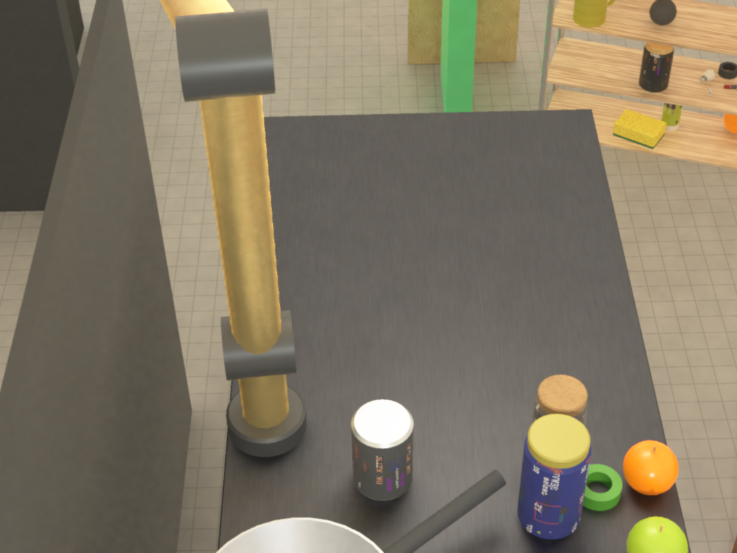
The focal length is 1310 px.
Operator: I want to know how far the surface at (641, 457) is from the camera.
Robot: 1.6 meters
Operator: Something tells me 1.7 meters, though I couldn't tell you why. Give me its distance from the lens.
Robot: 1.6 meters
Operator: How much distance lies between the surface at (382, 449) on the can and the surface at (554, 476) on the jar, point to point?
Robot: 0.2 meters
